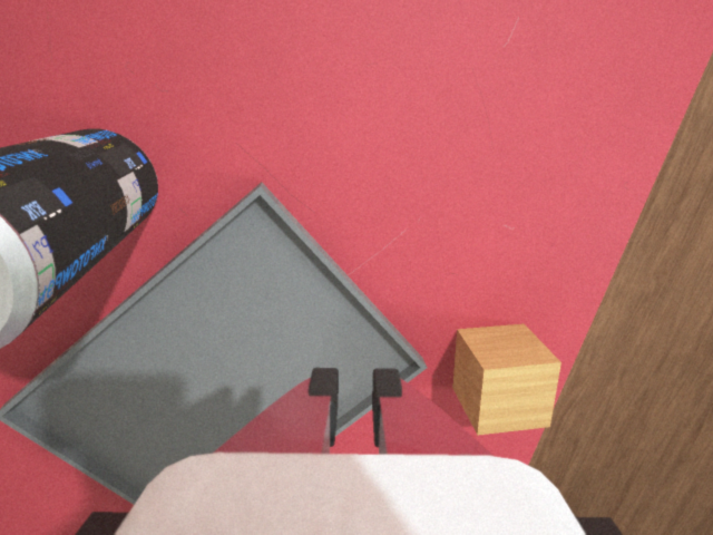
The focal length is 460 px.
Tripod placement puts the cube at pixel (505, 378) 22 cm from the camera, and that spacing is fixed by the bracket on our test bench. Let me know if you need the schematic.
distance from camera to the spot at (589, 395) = 95 cm
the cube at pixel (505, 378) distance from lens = 22 cm
